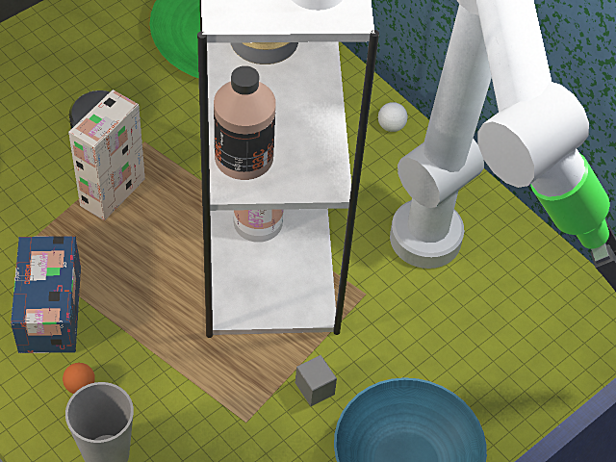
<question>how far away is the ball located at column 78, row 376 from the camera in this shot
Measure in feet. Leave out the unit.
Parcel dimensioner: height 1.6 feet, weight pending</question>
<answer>5.4</answer>
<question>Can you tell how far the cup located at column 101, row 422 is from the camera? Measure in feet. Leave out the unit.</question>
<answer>5.3</answer>
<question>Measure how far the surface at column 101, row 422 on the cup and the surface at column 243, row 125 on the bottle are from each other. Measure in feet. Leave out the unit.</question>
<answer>1.4</answer>
